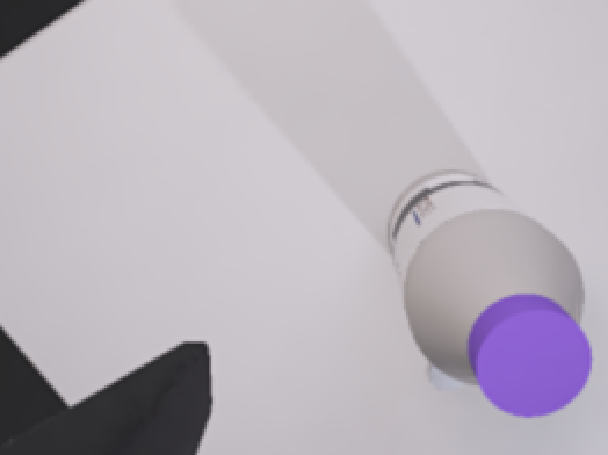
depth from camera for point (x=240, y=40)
294 mm.

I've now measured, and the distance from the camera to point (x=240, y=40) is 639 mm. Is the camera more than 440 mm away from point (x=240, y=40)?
Yes.

